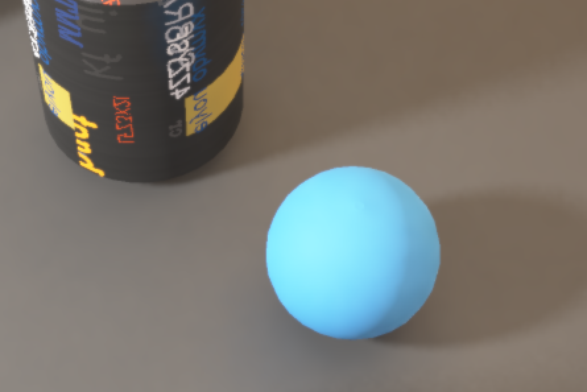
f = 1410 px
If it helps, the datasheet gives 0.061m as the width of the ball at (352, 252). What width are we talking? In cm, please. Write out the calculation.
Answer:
True size = 6.1 cm (as stated)
So the width is 6.1 cm.
